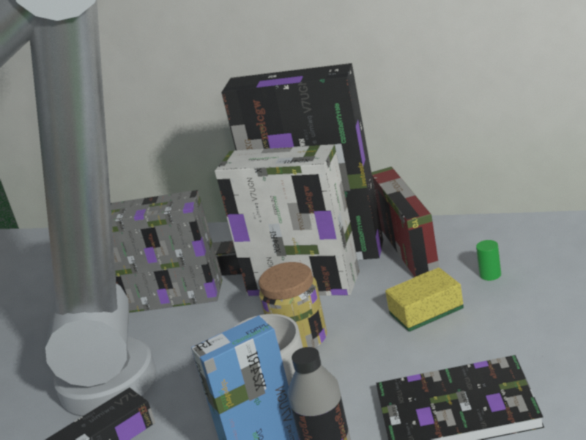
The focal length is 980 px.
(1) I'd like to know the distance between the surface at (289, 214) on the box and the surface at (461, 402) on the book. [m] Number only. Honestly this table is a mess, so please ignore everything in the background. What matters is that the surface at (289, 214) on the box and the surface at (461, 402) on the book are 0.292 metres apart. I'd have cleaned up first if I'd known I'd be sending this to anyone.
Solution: 0.292
